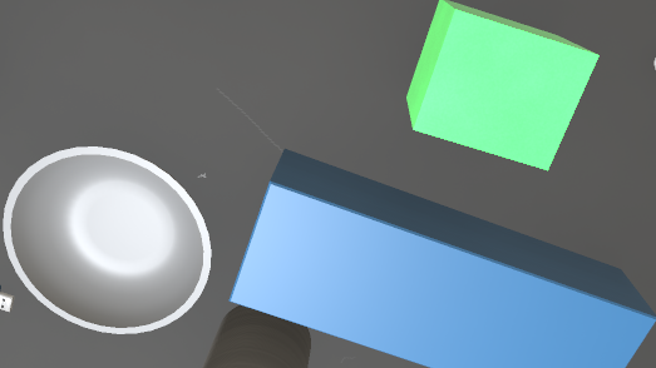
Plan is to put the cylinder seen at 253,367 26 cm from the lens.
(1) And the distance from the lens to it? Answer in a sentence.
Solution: Along the camera's viewing axis, the cylinder seen at 253,367 is 22.8 cm out.
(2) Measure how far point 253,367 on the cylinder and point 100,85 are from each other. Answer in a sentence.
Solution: From point 253,367 on the cylinder to point 100,85 it is 12.2 cm.
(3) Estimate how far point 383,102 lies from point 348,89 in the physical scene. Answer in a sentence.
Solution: Measured point to point, point 348,89 and point 383,102 are 1.4 cm apart.
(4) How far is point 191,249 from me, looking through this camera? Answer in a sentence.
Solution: The z-distance from the camera to point 191,249 is 25.5 cm.
